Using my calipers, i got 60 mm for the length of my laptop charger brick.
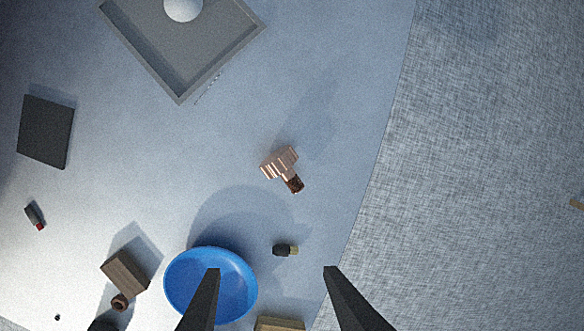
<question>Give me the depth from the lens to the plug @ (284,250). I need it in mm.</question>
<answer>Approx. 458 mm.</answer>
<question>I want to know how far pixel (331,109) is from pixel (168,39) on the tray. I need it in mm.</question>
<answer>Approx. 230 mm.</answer>
